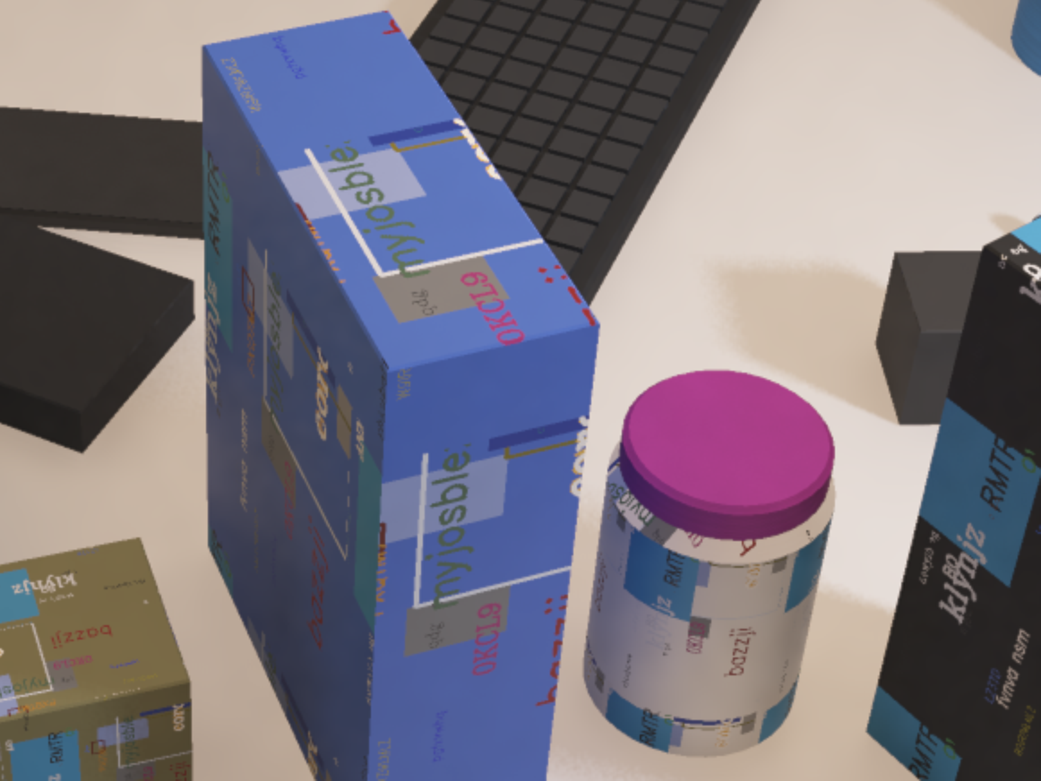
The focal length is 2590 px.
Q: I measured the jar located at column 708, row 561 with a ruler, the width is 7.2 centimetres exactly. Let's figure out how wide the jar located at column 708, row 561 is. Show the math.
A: Real size = 7.2 cm (from the question)
No estimate is needed, so the answer is 7.2 cm.
